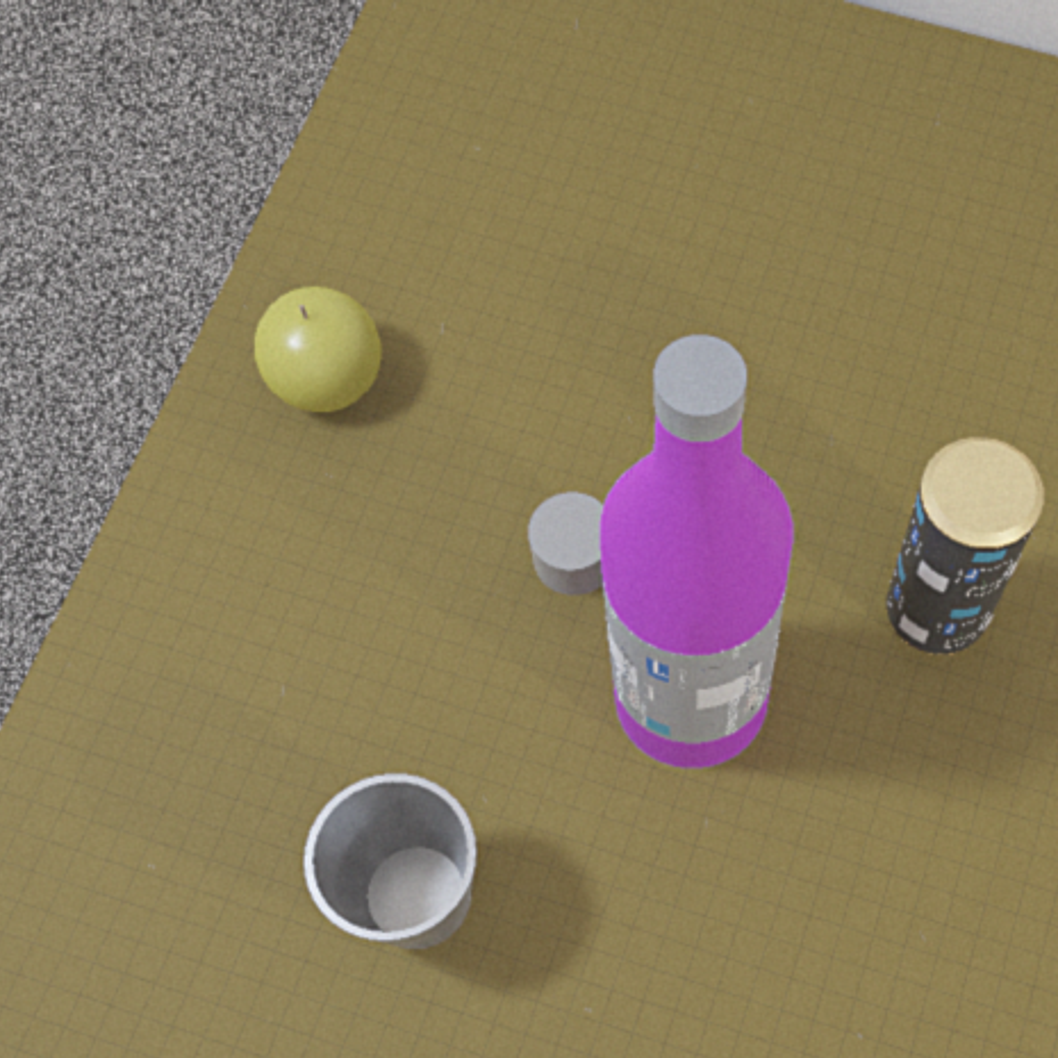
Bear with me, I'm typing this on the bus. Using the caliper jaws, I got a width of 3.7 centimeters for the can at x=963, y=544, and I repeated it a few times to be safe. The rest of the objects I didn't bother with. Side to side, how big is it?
3.7 centimeters.
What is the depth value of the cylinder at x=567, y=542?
57.8 centimeters.
